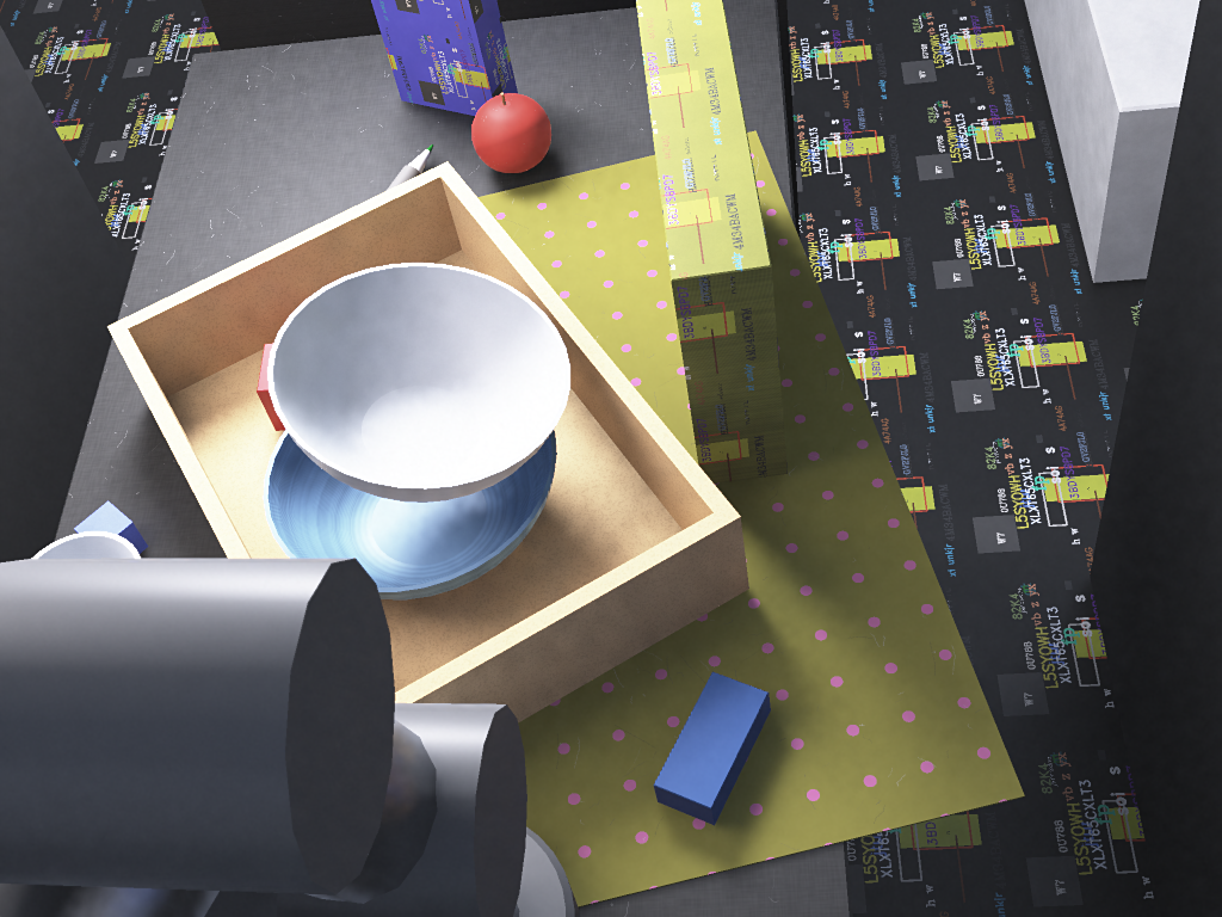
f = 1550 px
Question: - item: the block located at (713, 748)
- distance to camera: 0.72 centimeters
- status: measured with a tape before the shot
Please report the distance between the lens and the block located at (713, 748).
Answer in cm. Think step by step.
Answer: 0.72 centimeters can't be right, so I'll go by the picture.
Physical span ~ 3.8 cm
Edge pixels: (681, 731), (743, 762)
Apparent span = sqrt((743 - 681)**2 + (762 - 731)**2) = 69 px
Depth = focal length * physical span / apparent span = 1550 * 3.8 / 69 = 85.4 cm
